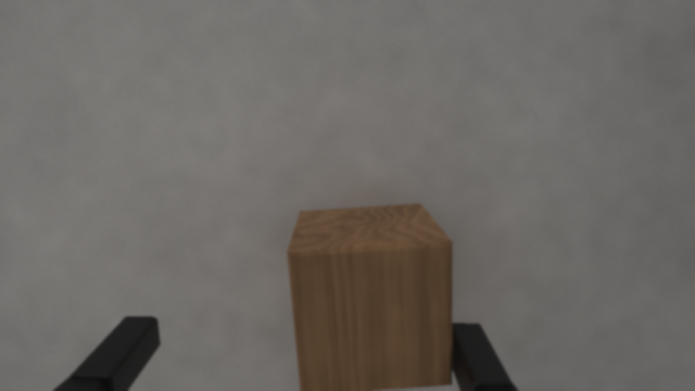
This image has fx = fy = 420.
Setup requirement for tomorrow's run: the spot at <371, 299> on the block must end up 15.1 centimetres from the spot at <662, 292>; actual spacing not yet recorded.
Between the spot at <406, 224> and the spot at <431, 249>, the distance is 1.6 centimetres.
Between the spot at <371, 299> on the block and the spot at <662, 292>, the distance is 10.7 centimetres.
